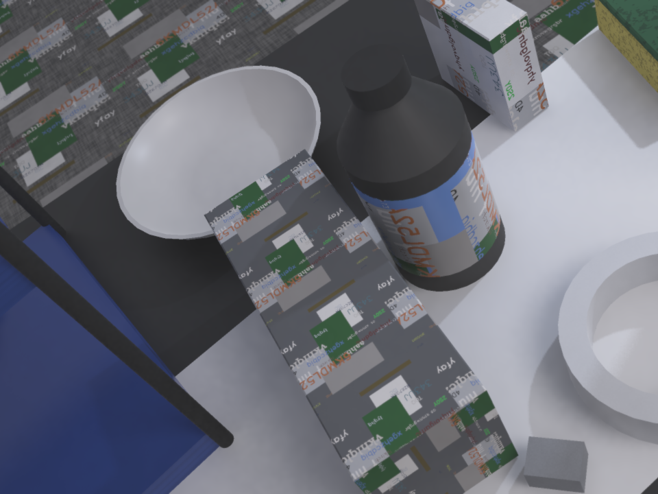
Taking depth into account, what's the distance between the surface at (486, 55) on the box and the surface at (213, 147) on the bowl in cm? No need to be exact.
22 cm

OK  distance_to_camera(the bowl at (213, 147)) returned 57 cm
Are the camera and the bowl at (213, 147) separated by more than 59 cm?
no

